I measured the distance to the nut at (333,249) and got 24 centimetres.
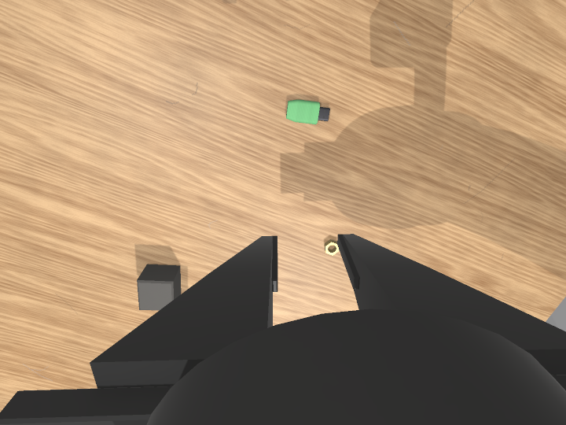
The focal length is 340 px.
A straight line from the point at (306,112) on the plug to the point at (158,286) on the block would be 14.3 centimetres long.
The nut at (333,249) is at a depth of 24 centimetres.
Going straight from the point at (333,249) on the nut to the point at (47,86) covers 20.2 centimetres.
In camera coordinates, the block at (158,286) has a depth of 21.8 centimetres.
